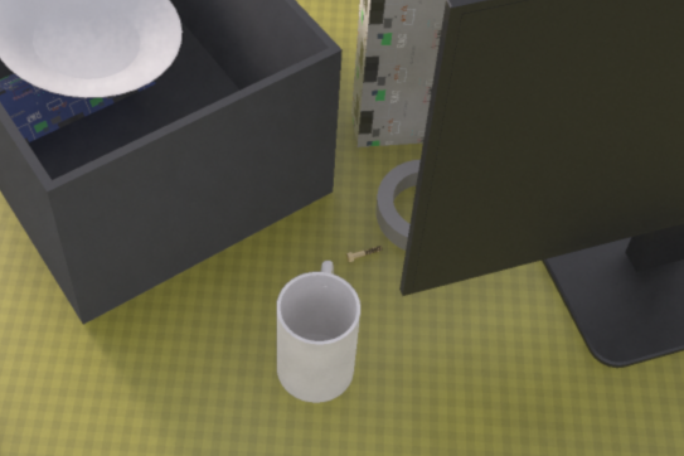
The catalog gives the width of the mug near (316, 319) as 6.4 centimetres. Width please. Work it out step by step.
True size = 6.4 cm (from the question)
There's nothing to calculate: the width is 6.4 cm.
